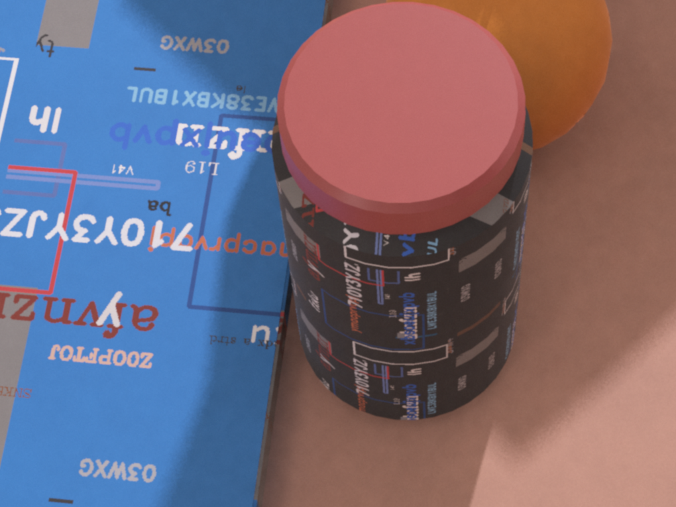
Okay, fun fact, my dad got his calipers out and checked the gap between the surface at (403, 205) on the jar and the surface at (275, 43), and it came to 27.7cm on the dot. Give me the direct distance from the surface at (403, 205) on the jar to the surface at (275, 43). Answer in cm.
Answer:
27.7
